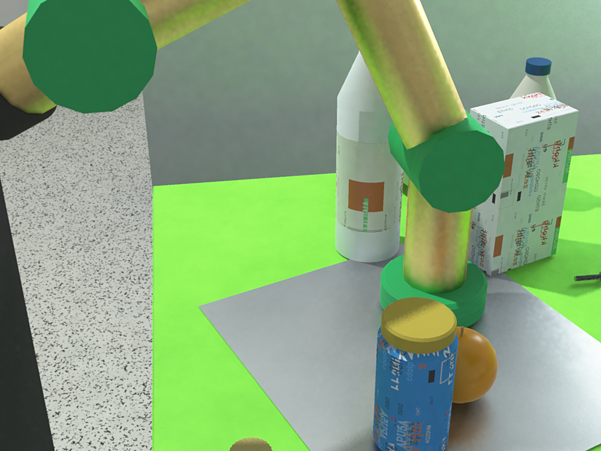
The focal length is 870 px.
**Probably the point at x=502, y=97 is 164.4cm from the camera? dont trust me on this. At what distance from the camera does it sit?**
140.6cm from the camera.

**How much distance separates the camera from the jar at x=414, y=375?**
Approximately 68.2cm.

